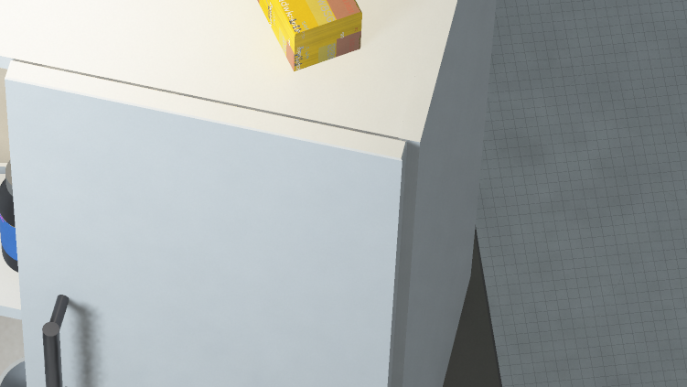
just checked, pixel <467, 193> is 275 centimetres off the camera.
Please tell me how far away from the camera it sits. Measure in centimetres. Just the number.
275
